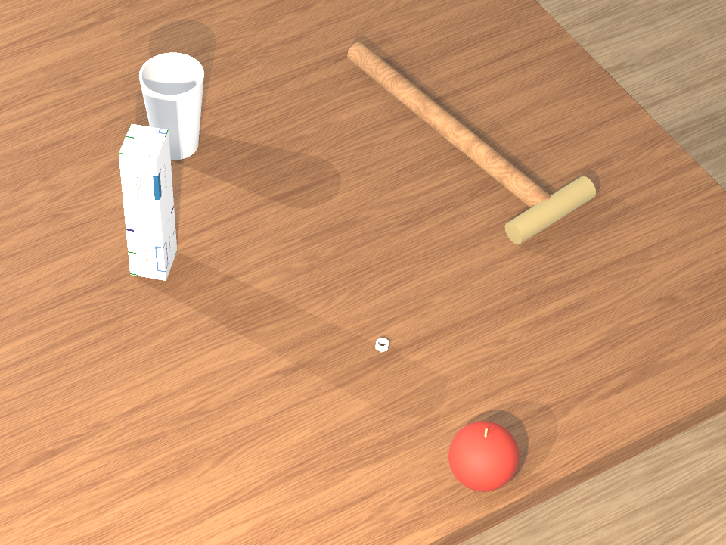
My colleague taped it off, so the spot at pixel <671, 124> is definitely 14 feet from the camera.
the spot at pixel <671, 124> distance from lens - 14 feet.
